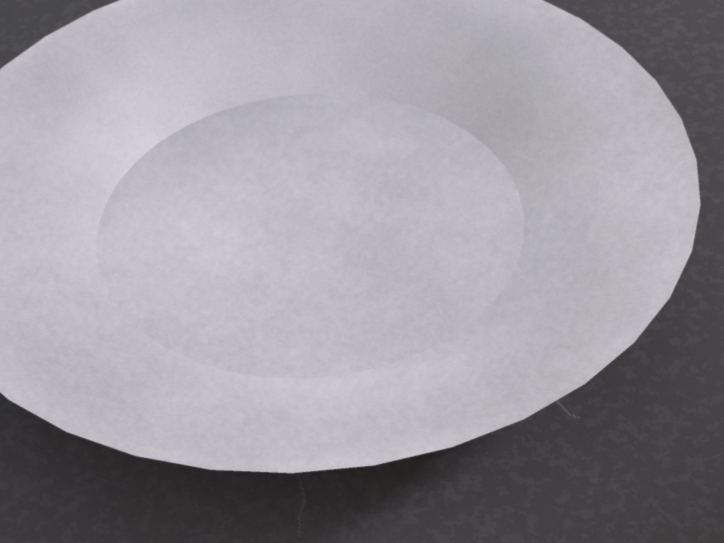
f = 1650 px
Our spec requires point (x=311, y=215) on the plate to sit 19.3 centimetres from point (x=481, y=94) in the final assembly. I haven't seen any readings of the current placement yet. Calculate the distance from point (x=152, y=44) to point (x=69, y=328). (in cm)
The distance is about 9.3 centimetres.
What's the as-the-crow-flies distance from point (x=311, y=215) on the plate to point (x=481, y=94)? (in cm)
Roughly 5.4 centimetres.
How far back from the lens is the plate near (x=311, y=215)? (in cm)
Looks like 36.4 centimetres.
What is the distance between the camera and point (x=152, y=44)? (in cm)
39.8 centimetres, roughly.
